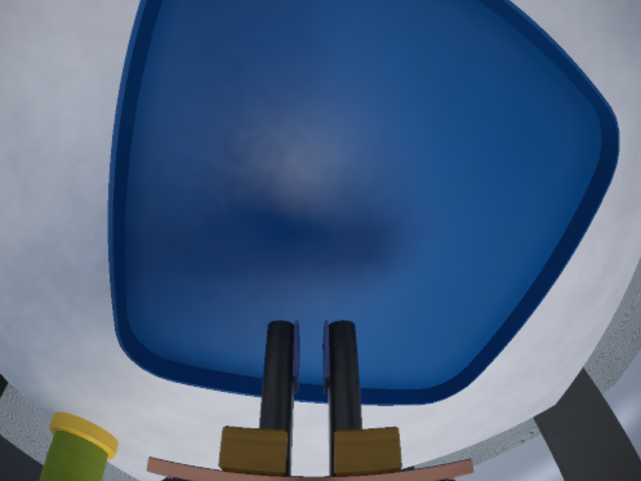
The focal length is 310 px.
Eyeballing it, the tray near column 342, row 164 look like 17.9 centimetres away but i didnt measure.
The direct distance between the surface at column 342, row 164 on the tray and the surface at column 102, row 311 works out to 16.6 centimetres.
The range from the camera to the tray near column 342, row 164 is 13 centimetres.
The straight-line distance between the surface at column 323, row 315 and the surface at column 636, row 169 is 28.6 centimetres.
